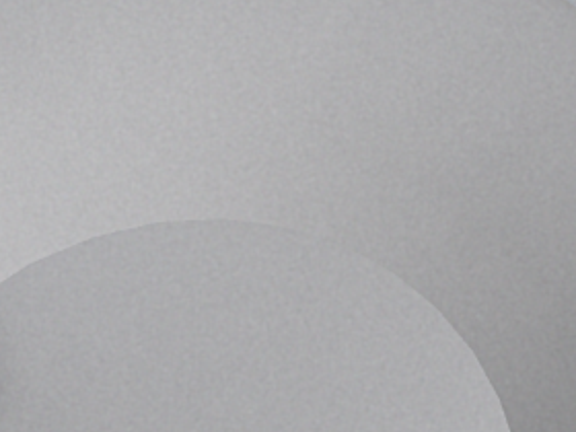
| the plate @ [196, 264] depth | 14.2 centimetres. |
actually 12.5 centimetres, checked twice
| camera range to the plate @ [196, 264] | 12.5 centimetres. |
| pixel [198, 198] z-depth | 12.3 centimetres. |
